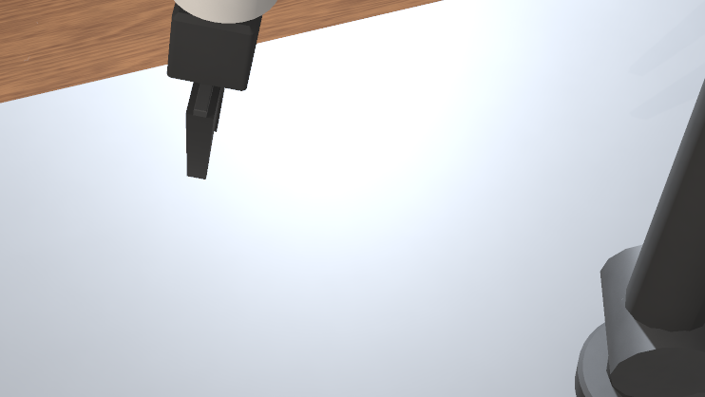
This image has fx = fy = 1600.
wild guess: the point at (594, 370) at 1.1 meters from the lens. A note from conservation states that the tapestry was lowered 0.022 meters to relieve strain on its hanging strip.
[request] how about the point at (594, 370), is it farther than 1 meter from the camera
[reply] Yes.
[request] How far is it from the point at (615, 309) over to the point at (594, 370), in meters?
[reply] 0.1
